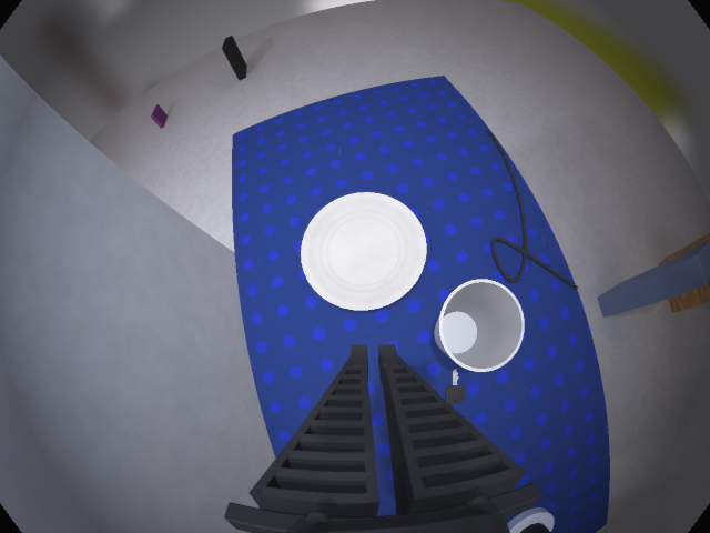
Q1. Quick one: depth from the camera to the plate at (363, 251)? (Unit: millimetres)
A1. ~371mm

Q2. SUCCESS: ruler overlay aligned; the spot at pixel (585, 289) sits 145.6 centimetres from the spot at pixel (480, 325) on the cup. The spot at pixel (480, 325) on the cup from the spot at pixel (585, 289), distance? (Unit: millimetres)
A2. 1456mm

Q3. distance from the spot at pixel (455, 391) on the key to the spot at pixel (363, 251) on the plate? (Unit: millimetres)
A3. ~228mm

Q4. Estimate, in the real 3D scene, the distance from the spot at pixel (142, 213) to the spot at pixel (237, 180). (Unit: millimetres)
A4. ~334mm

